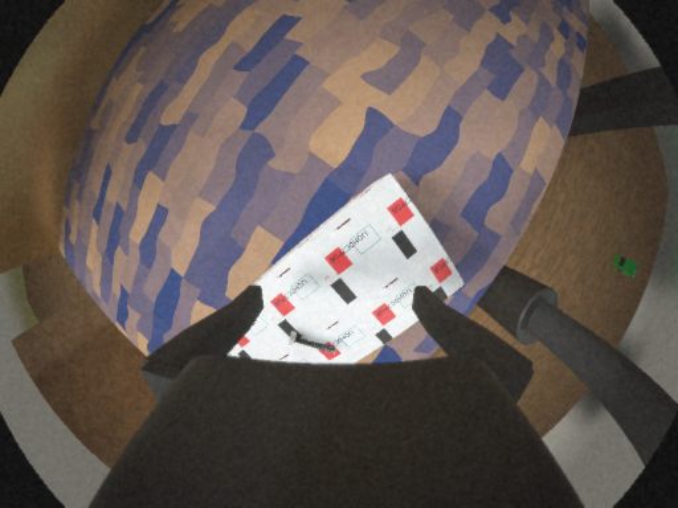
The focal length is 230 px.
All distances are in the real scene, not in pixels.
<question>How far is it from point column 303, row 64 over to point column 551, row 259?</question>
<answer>179 centimetres.</answer>
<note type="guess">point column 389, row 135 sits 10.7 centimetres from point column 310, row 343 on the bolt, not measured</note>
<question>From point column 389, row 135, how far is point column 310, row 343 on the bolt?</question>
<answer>20 centimetres.</answer>
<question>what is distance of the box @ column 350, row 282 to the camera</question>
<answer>16.4 centimetres.</answer>
